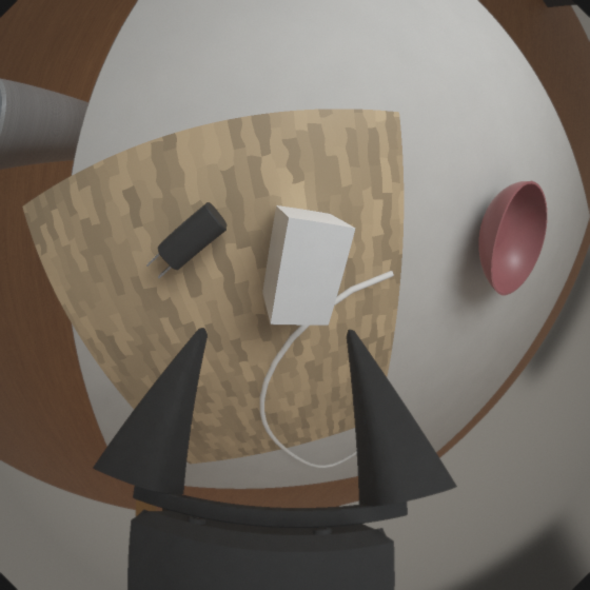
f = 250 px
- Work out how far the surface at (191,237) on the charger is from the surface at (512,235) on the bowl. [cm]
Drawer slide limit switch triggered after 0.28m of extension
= 37.6
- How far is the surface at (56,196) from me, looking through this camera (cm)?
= 12.5
